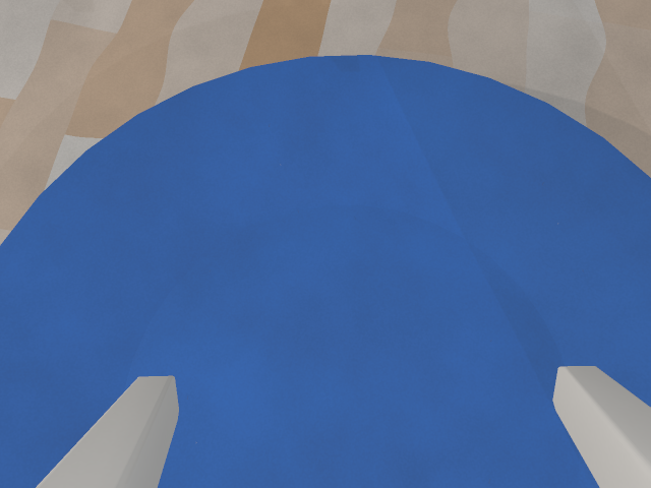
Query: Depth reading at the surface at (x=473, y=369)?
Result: 19.1 cm
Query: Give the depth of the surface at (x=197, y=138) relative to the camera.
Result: 21.1 cm
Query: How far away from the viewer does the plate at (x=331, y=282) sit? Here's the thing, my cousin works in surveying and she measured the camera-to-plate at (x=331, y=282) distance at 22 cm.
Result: 22 cm
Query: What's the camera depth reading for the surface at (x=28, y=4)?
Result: 27.7 cm
